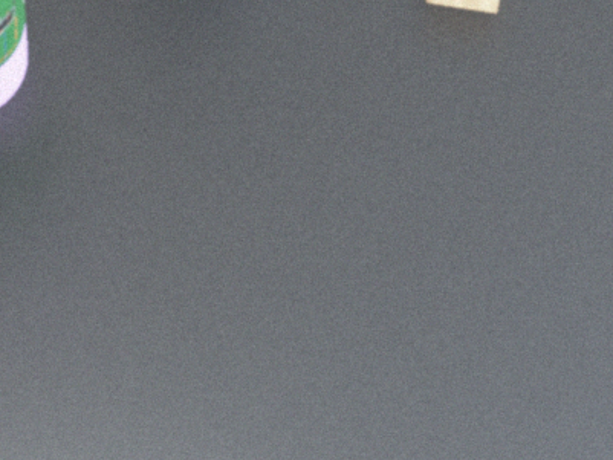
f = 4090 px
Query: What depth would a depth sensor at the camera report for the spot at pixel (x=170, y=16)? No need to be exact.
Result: roughly 2.2 m
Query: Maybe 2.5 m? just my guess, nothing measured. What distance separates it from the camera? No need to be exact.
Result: roughly 2.2 m
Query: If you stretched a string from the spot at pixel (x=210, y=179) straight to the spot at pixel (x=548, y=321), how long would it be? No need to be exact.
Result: roughly 0.2 m
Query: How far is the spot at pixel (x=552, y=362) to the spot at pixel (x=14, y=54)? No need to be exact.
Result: roughly 0.3 m
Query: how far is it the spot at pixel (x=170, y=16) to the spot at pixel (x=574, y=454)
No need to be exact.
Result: roughly 0.3 m
